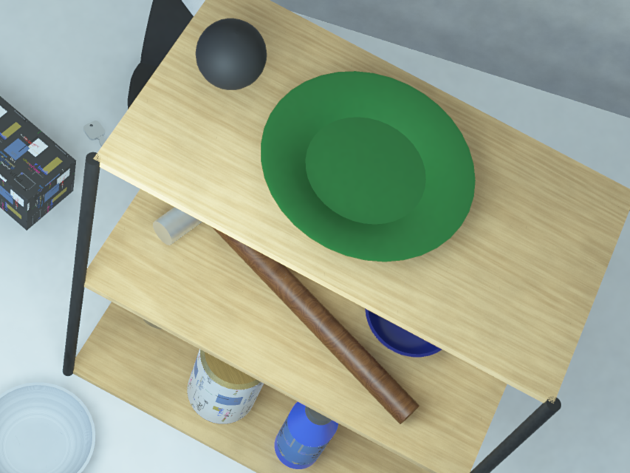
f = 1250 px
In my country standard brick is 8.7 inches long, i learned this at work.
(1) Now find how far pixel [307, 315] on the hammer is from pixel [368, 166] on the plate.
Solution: 7.9 inches
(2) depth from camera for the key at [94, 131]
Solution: 58 inches
